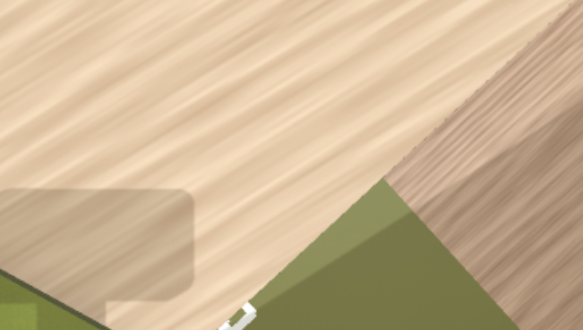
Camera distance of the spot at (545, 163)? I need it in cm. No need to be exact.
20
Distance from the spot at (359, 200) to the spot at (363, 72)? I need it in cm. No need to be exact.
3
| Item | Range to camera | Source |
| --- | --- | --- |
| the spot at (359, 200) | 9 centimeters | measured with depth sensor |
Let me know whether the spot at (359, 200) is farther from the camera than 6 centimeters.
yes
